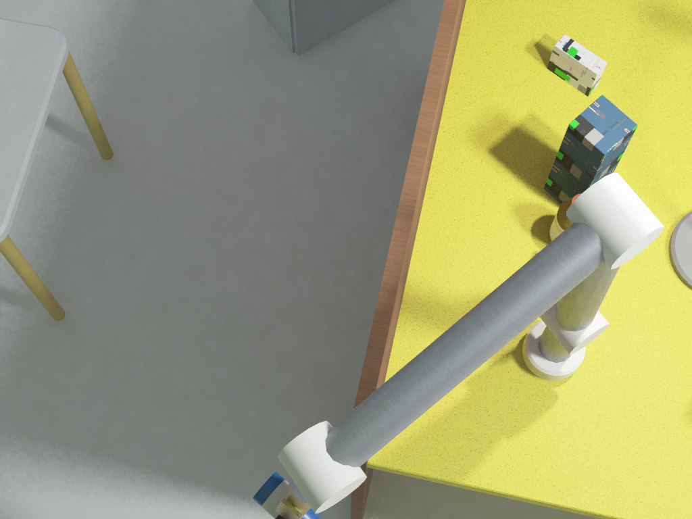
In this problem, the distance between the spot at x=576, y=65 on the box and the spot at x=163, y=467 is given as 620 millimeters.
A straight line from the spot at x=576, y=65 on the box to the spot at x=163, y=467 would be 620 millimeters long.
